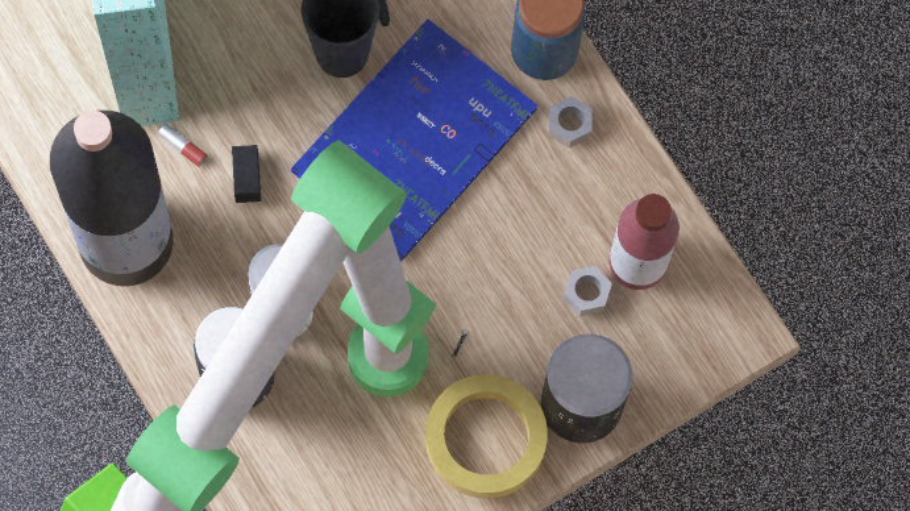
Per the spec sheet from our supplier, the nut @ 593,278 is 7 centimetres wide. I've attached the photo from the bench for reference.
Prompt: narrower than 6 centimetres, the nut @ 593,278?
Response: No.

